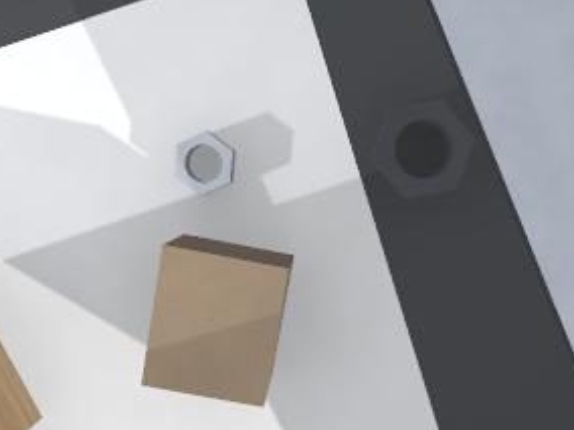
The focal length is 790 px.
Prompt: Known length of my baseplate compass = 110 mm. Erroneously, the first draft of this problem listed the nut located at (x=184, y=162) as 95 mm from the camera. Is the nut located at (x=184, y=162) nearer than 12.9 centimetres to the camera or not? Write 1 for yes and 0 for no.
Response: 0

